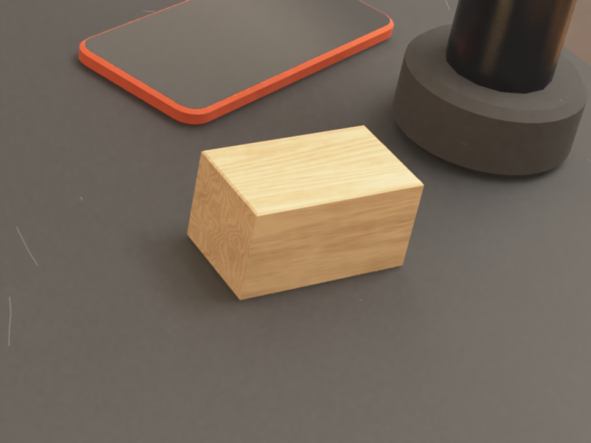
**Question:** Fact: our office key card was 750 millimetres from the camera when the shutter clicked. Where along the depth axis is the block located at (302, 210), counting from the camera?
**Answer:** Roughly 599 millimetres

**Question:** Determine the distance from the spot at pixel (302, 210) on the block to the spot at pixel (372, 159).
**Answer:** Roughly 48 millimetres

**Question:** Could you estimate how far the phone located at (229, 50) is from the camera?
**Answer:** Roughly 751 millimetres

